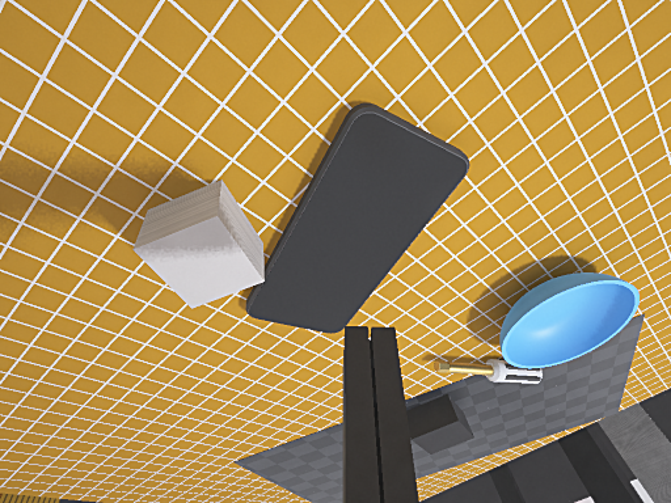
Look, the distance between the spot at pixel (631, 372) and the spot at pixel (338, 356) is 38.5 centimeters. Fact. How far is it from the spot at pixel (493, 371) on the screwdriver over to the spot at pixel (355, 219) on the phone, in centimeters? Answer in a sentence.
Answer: It comes to 24.2 centimeters.
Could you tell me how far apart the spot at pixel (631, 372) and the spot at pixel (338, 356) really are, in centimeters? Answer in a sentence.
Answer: It comes to 38.5 centimeters.
